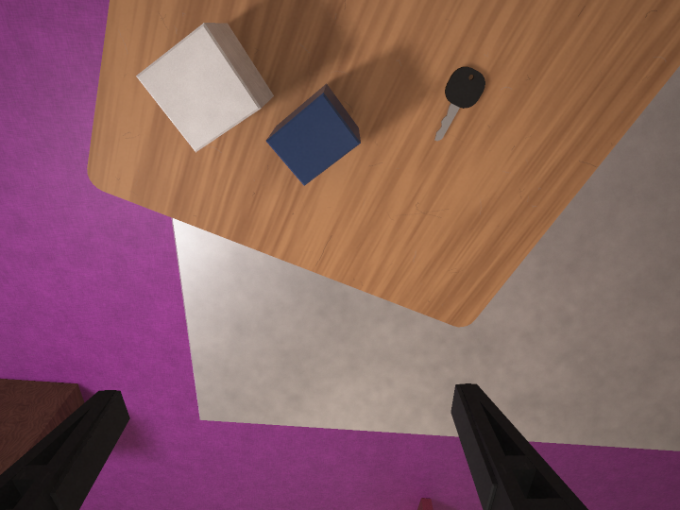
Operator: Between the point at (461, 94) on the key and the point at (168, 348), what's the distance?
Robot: 131.8 cm
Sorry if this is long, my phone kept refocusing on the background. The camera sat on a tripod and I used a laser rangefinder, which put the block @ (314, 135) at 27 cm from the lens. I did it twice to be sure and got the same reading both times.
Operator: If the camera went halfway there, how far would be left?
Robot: 13.5 cm
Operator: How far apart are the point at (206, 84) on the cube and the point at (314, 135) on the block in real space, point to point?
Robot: 7.5 cm
